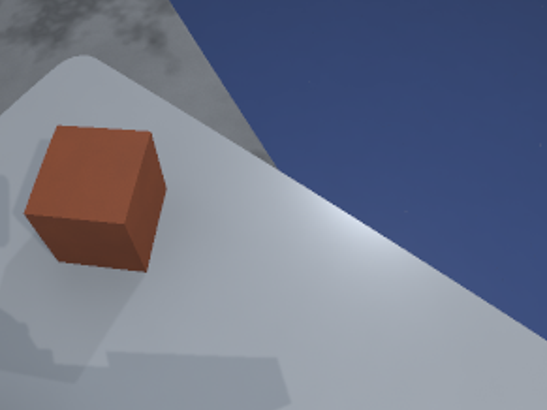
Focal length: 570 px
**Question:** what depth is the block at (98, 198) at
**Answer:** 0.21 m

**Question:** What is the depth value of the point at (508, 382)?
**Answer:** 0.213 m

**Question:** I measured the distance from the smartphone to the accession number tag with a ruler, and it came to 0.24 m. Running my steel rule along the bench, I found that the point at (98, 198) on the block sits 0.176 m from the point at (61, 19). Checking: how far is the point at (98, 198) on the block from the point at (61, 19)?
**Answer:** 0.176 m

